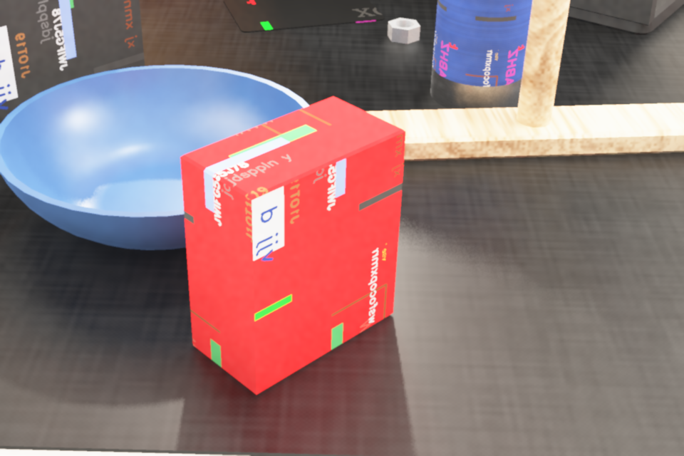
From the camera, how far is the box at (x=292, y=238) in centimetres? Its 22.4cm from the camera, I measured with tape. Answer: 22.4 cm.
